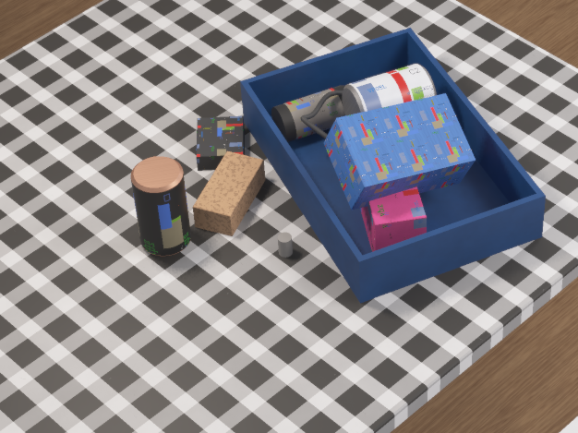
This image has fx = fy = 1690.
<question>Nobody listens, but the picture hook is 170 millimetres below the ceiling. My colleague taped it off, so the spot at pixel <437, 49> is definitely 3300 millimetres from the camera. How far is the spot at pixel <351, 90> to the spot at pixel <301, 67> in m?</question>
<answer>0.17 meters</answer>
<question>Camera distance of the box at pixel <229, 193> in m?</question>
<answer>2.96 meters</answer>
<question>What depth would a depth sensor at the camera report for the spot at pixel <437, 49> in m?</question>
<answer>3.3 meters</answer>
